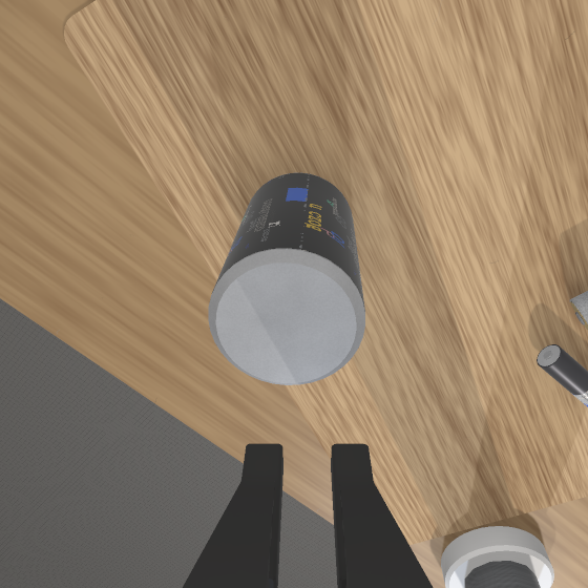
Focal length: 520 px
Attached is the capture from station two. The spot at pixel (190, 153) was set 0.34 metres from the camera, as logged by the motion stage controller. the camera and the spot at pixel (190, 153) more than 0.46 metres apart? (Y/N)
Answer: N
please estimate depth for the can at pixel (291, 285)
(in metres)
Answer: 0.23 metres
